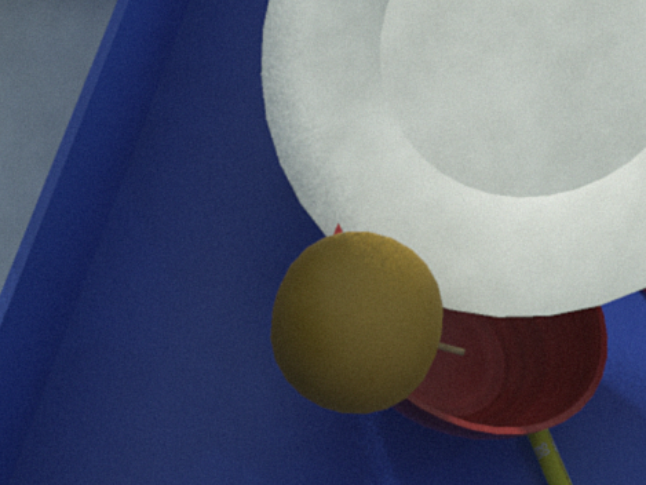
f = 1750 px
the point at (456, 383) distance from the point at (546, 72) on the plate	14 cm.
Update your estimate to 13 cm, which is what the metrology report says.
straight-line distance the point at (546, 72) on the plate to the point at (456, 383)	13 cm.
